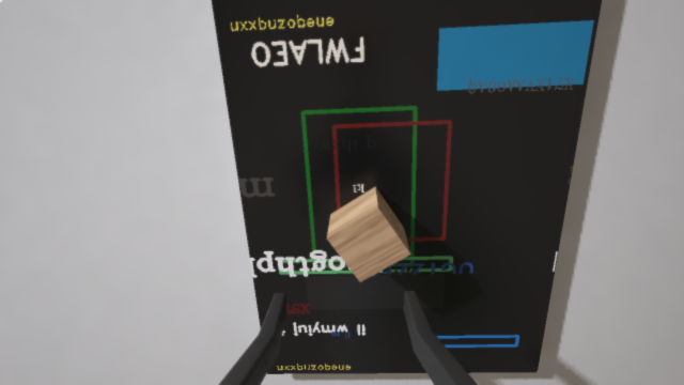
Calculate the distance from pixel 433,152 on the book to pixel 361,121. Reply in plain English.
Between pixel 433,152 on the book and pixel 361,121, the distance is 0.037 m.
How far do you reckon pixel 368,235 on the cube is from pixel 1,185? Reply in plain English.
The vector from pixel 368,235 on the cube to pixel 1,185 has a length of 0.201 m.
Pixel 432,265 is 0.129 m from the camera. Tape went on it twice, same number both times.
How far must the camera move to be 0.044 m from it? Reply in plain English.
That would be 0.085 m.
